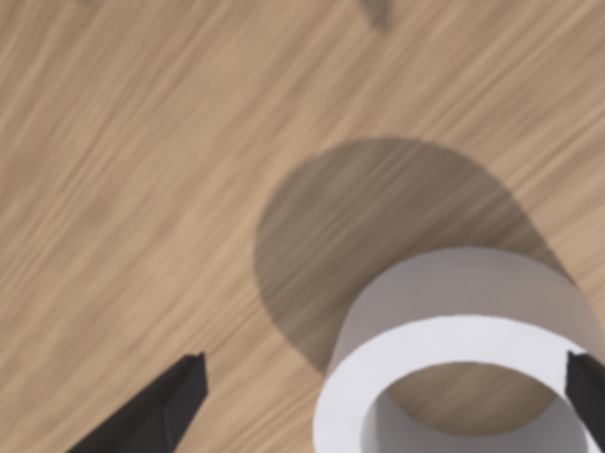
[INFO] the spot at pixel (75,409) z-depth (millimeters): 297
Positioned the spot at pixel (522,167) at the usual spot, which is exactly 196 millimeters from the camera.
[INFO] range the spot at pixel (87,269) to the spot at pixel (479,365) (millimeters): 171
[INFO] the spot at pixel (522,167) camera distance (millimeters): 196
